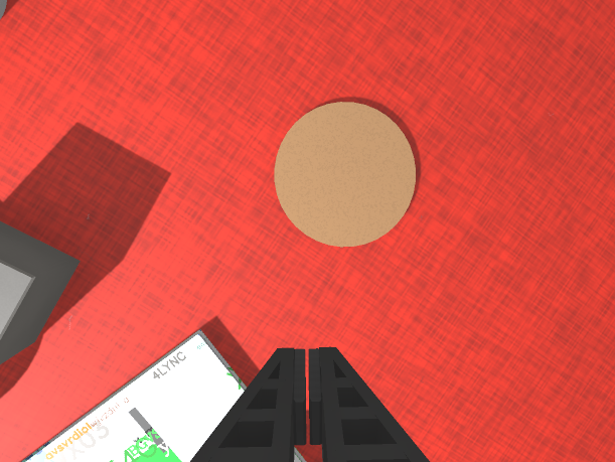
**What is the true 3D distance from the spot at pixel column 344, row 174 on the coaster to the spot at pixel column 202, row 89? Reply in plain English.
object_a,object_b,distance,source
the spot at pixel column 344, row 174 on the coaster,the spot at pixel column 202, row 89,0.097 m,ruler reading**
Taking depth into account, the spot at pixel column 344, row 174 on the coaster and the spot at pixel column 202, row 89 are 0.097 m apart.

